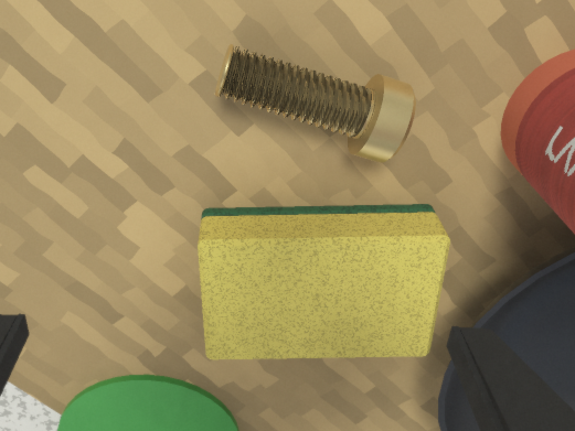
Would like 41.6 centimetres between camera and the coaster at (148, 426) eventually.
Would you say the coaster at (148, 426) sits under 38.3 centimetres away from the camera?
Yes
